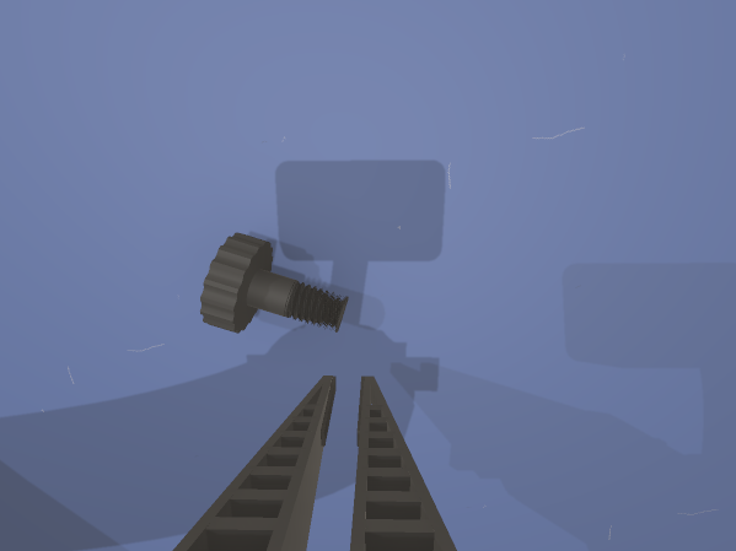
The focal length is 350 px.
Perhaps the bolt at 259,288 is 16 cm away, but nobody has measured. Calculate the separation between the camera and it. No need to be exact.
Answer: 13 cm.
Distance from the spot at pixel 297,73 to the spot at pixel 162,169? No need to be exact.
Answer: 7 cm.
